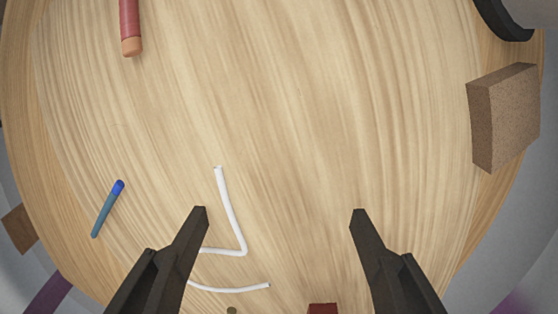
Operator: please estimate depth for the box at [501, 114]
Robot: Somewhere near 8.4 cm.
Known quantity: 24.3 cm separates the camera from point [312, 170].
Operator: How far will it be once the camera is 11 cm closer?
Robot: It works out to 13.3 cm.
